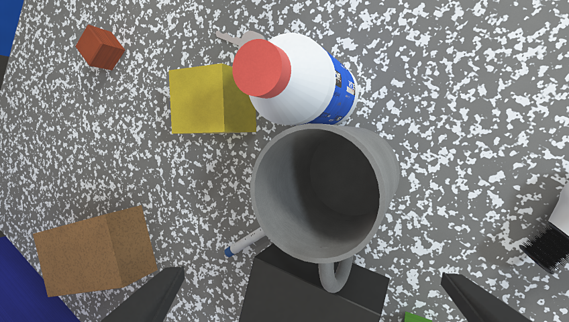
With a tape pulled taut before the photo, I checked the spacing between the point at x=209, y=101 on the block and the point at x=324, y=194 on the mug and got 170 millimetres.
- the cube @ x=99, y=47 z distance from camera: 463 millimetres.
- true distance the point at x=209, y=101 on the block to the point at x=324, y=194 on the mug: 170 millimetres.
